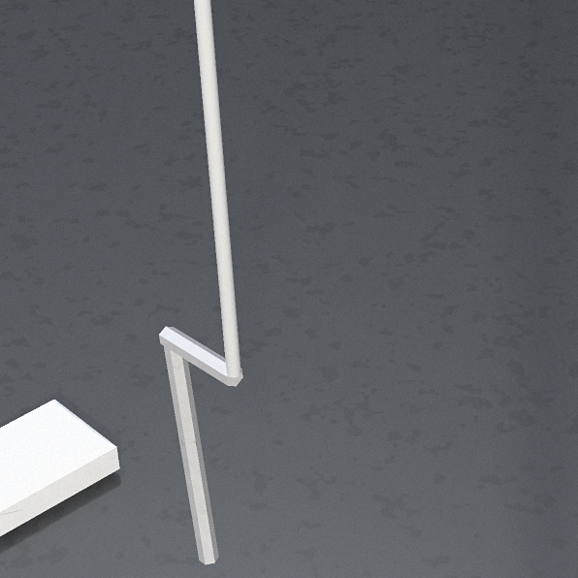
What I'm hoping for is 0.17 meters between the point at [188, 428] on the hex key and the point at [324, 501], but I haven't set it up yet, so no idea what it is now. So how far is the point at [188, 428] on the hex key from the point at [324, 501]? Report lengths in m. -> 0.22 meters
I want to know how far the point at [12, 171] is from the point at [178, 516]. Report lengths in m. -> 0.2 meters
